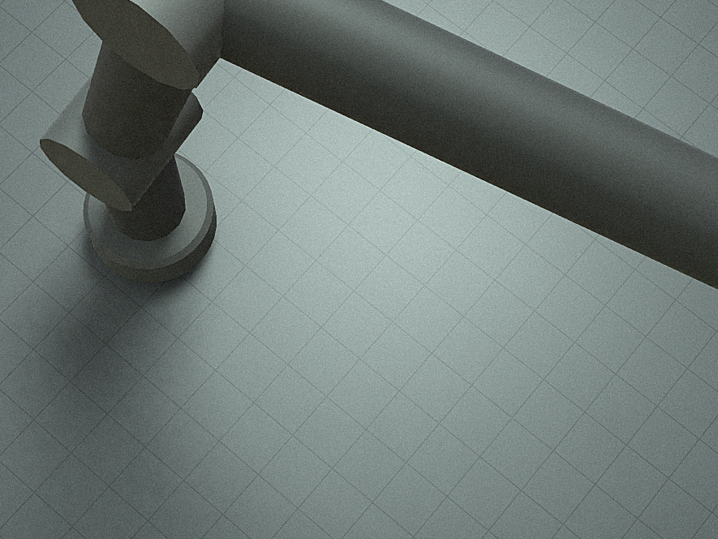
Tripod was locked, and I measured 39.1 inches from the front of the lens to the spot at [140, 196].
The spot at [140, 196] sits 39.1 inches from the camera.
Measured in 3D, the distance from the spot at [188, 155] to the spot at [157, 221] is 4.6 inches.
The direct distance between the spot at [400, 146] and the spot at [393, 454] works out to 10.2 inches.
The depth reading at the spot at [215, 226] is 45.5 inches.
